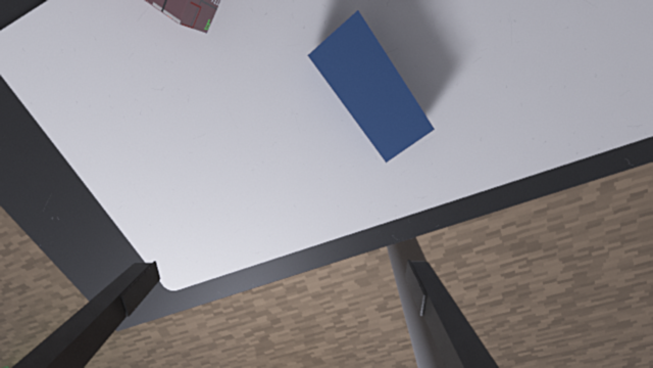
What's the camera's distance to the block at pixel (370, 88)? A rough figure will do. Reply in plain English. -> Roughly 22 cm.
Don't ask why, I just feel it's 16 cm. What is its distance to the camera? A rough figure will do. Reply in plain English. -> I'd say 22 cm.
